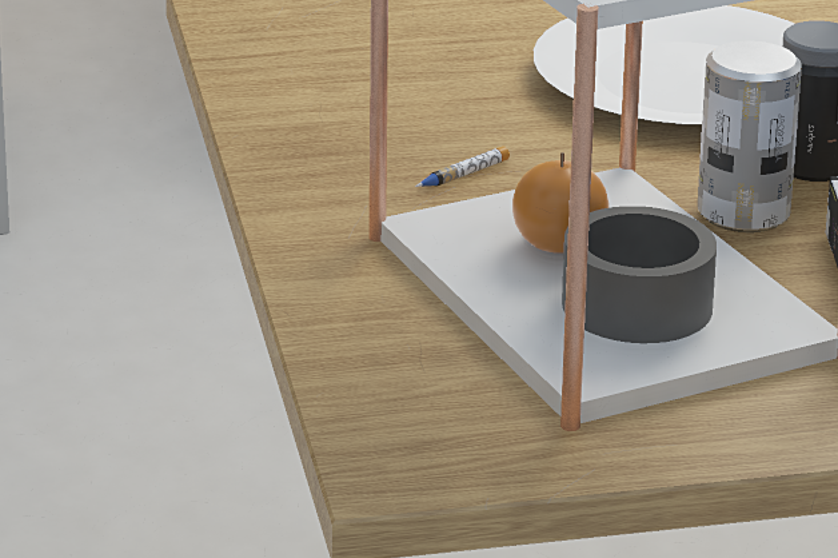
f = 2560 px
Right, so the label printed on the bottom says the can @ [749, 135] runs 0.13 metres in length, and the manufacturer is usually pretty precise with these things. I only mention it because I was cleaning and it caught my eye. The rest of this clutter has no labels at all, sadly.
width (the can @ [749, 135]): 0.06 metres
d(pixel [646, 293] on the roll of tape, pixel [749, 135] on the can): 0.2 metres
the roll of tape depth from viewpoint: 1.57 metres
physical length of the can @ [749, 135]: 0.13 metres
